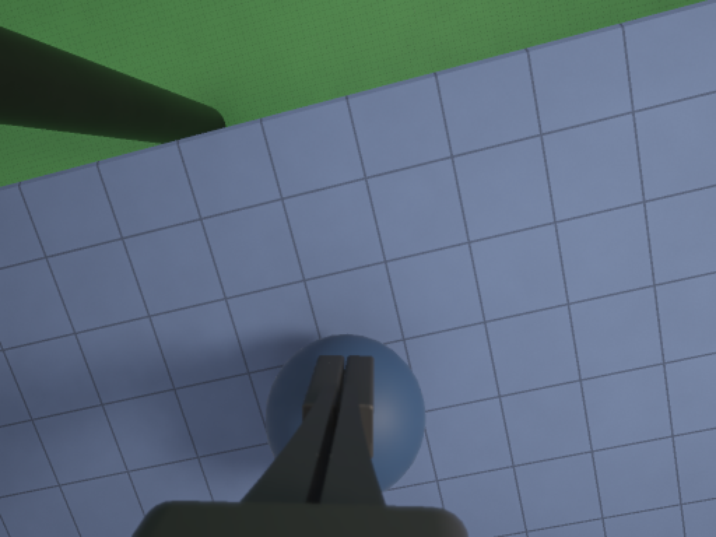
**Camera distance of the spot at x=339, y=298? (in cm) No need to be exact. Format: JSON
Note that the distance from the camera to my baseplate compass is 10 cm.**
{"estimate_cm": 22}

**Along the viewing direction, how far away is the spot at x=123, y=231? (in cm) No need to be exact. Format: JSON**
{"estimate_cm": 22}

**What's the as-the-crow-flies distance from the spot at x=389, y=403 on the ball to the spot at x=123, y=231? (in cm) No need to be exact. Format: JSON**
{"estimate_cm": 15}

